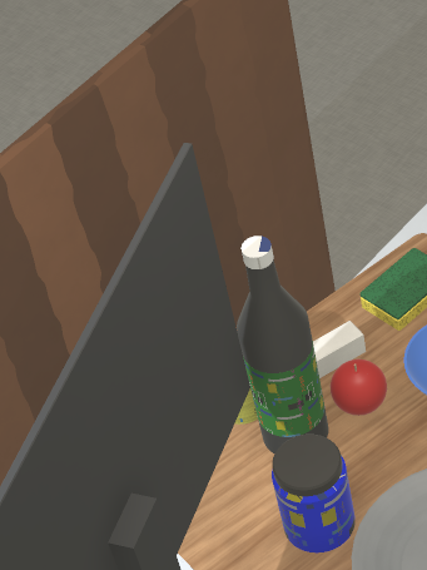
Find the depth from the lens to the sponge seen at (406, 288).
6.1 ft
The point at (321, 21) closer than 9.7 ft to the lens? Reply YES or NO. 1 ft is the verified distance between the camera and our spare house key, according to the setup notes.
NO
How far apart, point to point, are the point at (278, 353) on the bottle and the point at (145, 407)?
0.8 ft
